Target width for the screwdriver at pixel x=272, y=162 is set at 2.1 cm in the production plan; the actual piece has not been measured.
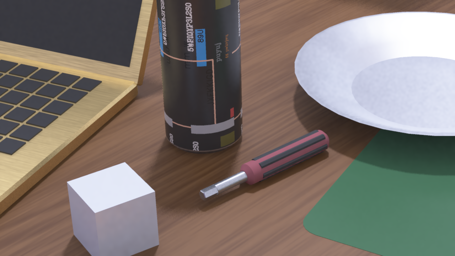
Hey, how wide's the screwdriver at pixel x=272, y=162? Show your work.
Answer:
Distance from the camera ≈ 64.6 cm
Edge pixels: (259, 155), (269, 177)
Size in the image = √((269 − 259)² + (177 − 155)²) = 24 px
Focal length ≈ 1010 px
True size = distance from the camera × size in the image ÷ focal length = 64.6 × 24 ÷ 1010 = 1.5 cm
